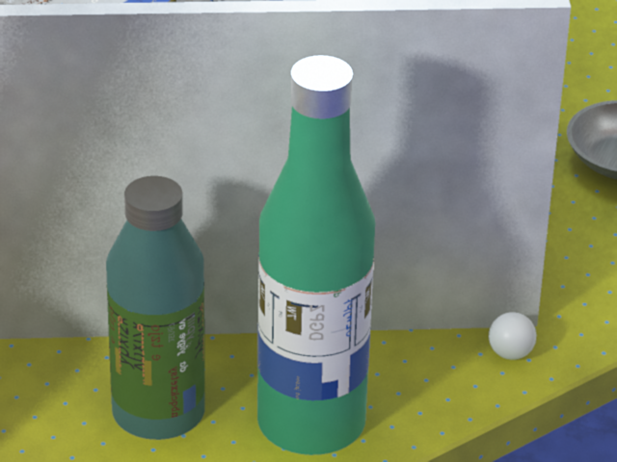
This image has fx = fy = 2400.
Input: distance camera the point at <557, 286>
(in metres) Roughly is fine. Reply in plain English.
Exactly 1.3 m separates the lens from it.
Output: Along the camera's viewing axis, the point at <557, 286> is 1.3 m out.
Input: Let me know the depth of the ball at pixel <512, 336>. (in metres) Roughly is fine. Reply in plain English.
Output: The camera sees the ball at pixel <512, 336> at a depth of 1.2 m.
